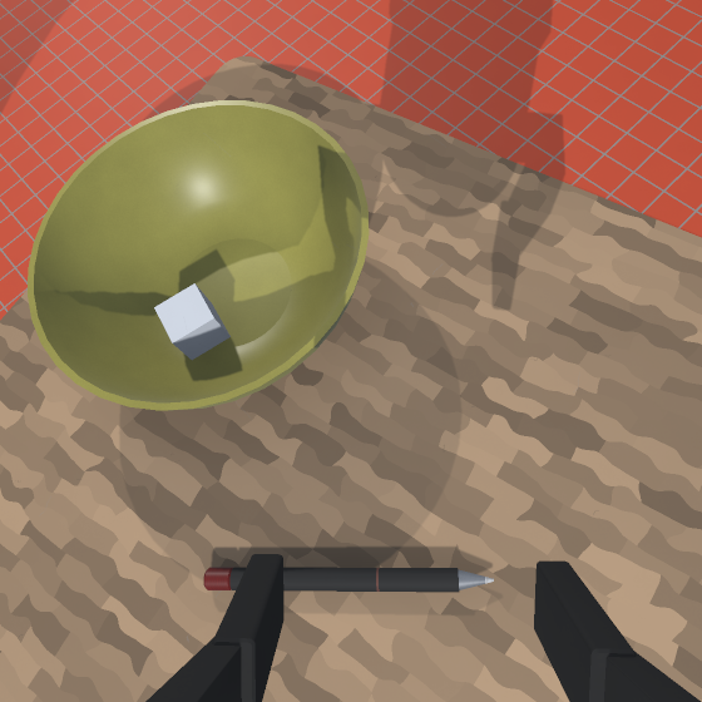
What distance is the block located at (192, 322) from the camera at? 11 inches
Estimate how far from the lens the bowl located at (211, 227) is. 12 inches
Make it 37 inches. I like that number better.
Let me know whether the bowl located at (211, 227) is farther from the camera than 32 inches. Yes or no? no
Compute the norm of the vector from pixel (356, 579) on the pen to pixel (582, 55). 12 inches
